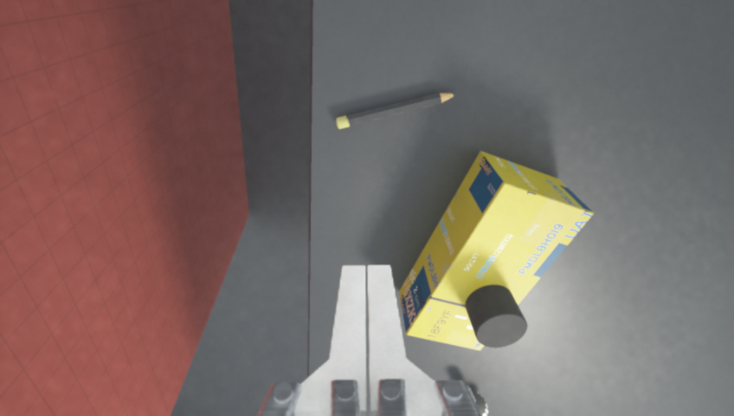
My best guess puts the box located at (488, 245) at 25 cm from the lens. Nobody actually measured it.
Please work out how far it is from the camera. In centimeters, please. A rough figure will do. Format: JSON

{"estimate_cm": 30}

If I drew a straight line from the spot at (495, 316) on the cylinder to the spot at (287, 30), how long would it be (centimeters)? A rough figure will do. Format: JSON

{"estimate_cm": 105}

